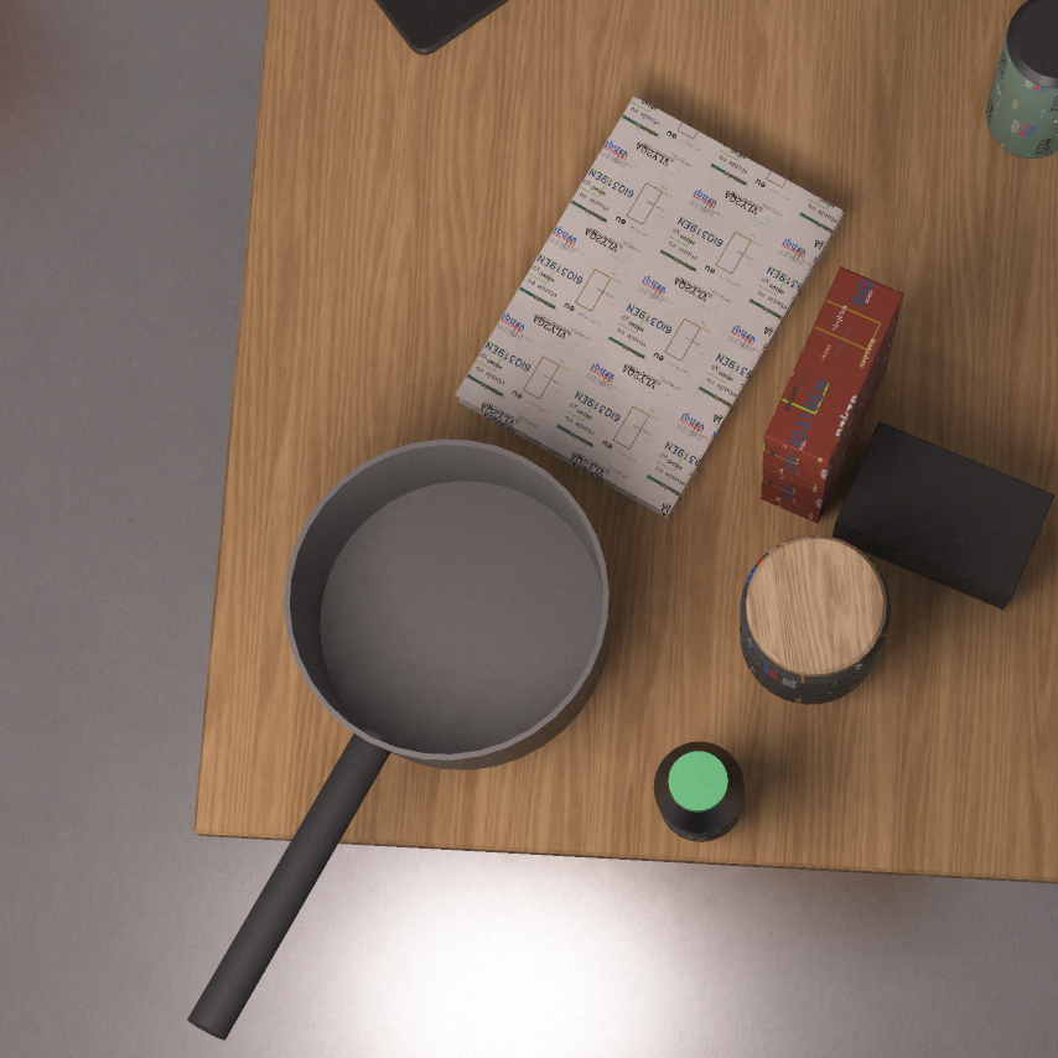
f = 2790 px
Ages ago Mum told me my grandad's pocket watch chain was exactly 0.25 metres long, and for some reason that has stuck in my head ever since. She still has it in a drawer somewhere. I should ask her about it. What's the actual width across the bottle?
0.05 metres, roughly.

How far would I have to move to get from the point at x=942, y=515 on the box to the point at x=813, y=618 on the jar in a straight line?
It comes to 0.12 metres.

